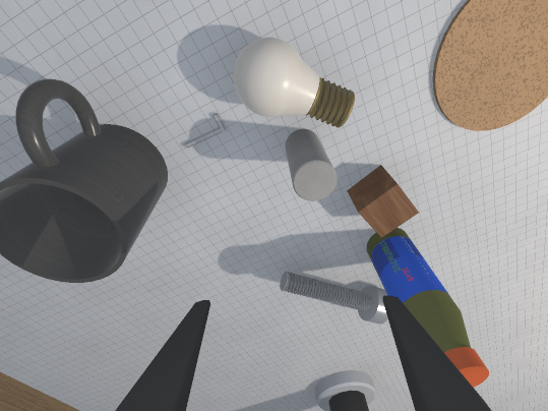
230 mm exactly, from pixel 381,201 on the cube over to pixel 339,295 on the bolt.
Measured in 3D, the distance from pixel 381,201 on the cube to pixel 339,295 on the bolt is 230 mm.
